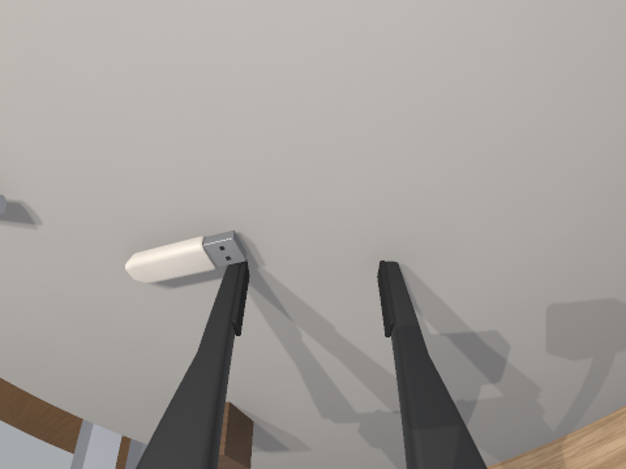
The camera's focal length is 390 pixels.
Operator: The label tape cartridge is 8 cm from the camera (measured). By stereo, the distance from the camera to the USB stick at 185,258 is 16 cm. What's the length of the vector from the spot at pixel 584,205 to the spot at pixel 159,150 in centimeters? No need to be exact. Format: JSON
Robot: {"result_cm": 19}
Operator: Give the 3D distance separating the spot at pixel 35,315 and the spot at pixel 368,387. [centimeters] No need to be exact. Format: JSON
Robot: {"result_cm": 24}
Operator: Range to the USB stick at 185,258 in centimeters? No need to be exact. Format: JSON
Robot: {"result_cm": 16}
